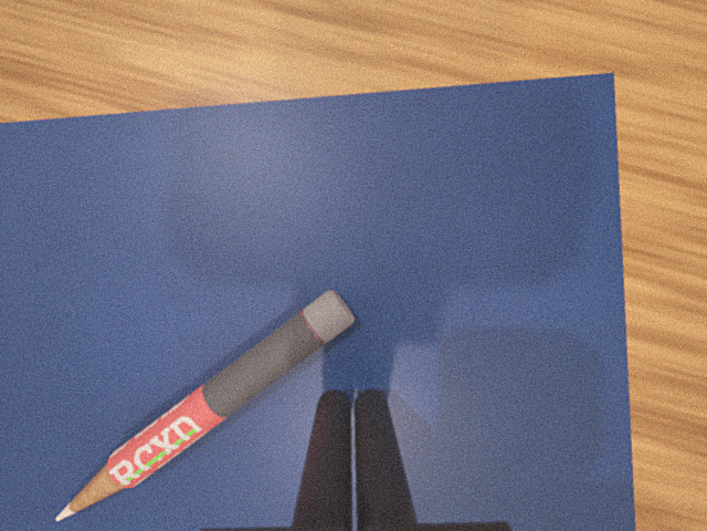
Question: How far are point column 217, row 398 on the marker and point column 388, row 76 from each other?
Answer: Point column 217, row 398 on the marker and point column 388, row 76 are 123 mm apart.

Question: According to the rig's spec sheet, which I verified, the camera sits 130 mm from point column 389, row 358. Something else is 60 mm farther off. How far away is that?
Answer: It works out to 190 mm.

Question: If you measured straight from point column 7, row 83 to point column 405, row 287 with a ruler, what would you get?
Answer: As the crow flies, point column 7, row 83 to point column 405, row 287 is 155 mm.

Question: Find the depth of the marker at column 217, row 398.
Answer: The z-distance from the camera to the marker at column 217, row 398 is 118 mm.

